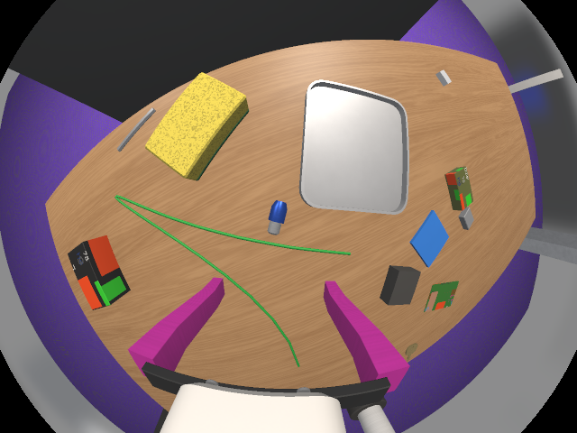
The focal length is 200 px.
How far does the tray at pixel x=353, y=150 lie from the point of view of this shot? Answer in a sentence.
I'd estimate 21.7 centimeters.

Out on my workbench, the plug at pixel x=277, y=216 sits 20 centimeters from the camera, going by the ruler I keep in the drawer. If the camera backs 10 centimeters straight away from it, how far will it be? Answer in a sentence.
That comes to 30 centimeters.

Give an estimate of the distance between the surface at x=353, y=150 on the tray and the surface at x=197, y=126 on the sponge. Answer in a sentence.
It comes to 17.3 centimeters.

